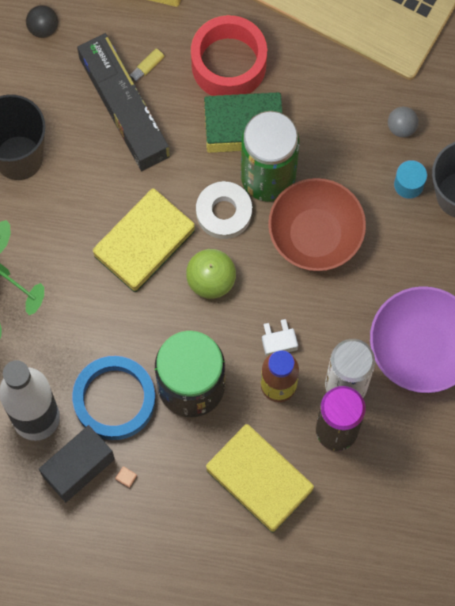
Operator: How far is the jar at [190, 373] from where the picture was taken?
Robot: Looks like 2.23m.
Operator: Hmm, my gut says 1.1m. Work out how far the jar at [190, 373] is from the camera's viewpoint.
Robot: Depth: 2.23m.
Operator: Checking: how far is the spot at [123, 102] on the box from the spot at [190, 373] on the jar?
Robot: It comes to 0.4m.
